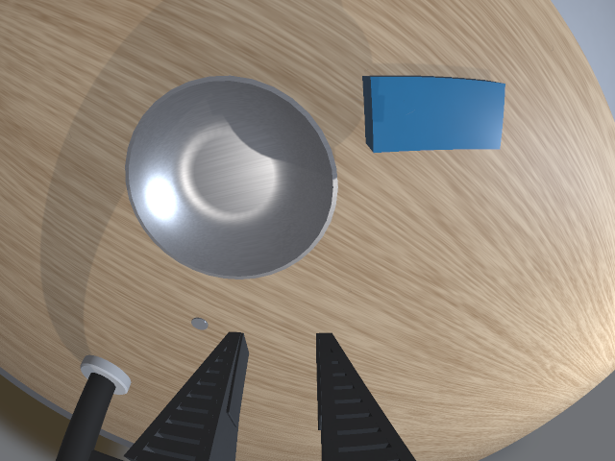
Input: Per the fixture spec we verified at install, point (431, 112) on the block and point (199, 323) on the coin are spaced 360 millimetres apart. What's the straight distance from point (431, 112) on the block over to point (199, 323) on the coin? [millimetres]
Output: 360 millimetres
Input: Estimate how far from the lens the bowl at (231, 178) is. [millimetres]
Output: 258 millimetres
